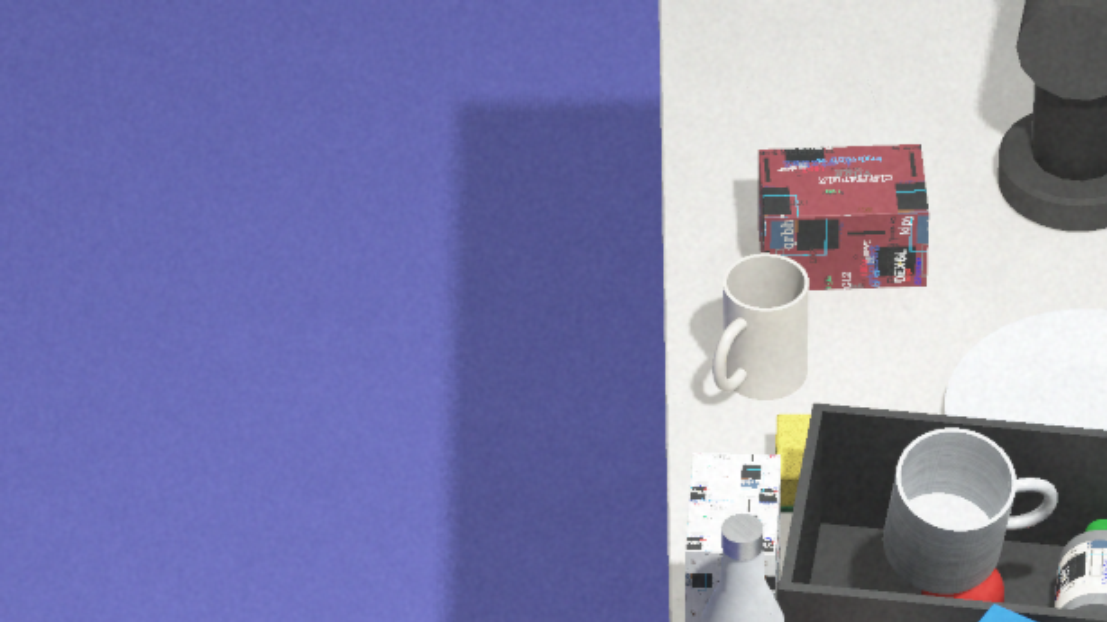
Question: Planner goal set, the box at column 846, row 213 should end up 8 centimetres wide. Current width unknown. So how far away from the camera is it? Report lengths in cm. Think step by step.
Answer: Real size: about 13.4 cm
Edge pixels: (758, 220), (927, 214)
Apparent size = sqrt((927 - 758)^2 + (220 - 214)^2) = 169 px
Focal length: about 5610 px
Depth = focal length * real size / apparent size = 5610 * 13.4 / 169 = 444.8 cm
